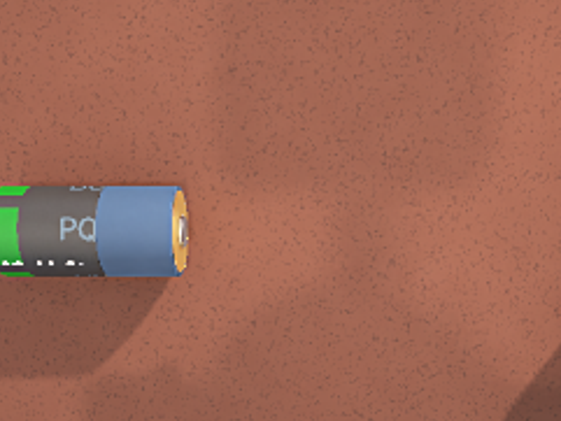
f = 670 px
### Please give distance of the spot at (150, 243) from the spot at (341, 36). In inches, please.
~3.2 inches

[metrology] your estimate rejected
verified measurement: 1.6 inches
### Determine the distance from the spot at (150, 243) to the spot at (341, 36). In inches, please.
1.6 inches

